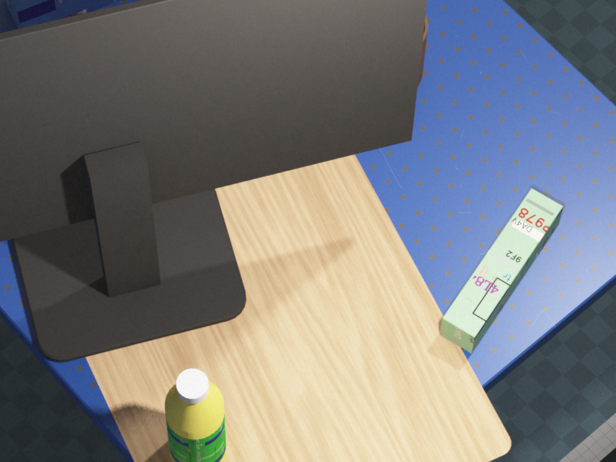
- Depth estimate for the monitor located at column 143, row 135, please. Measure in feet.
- Roughly 7 ft
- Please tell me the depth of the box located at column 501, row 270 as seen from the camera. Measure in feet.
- Roughly 7.6 ft
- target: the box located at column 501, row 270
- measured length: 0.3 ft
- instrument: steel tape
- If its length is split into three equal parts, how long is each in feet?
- 0.1 ft
